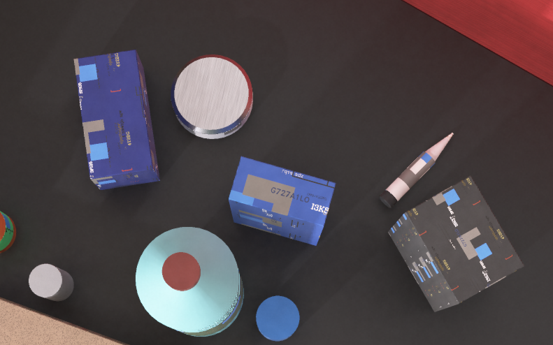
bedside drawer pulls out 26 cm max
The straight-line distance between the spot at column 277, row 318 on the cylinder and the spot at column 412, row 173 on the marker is 21 cm.
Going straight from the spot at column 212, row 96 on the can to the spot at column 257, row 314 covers 23 cm.
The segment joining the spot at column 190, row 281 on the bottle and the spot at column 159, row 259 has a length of 6 cm.
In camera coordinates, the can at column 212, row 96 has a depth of 130 cm.
